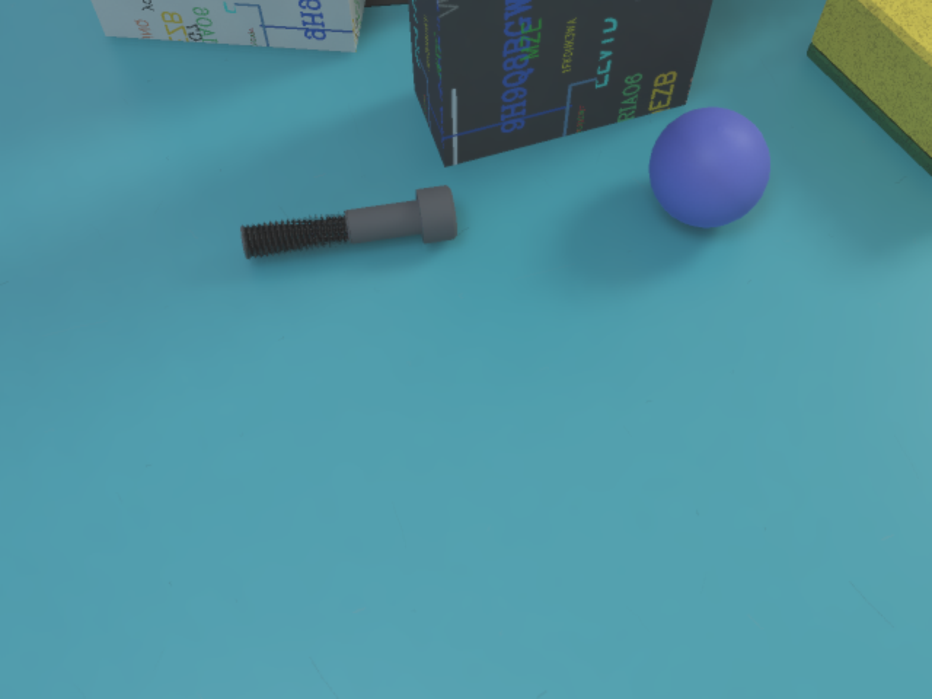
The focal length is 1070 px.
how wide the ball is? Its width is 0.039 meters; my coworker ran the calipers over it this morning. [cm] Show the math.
True span = 3.9 cm (given)
There's nothing to calculate: the width is 3.9 cm.
